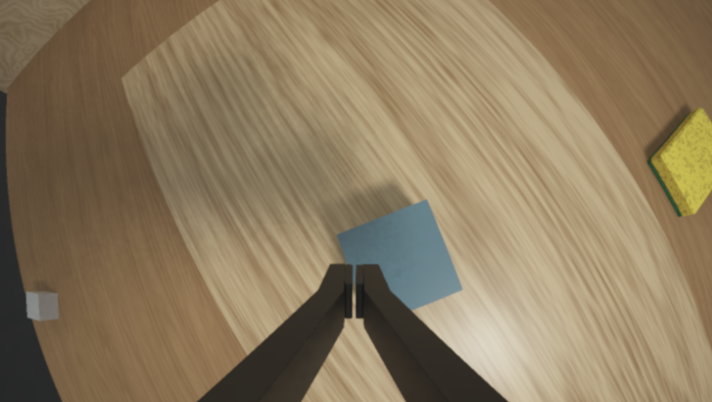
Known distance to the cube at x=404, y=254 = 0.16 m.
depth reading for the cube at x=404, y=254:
0.16 m.
